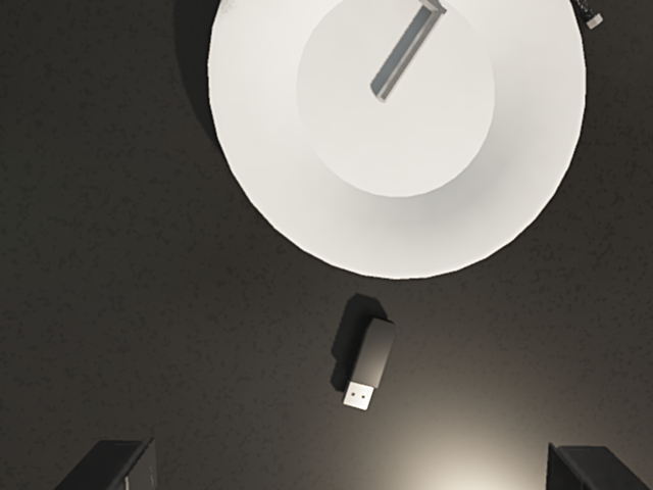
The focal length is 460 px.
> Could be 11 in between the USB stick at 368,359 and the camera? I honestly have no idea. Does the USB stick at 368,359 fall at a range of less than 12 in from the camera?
yes
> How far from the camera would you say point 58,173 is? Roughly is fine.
8 in
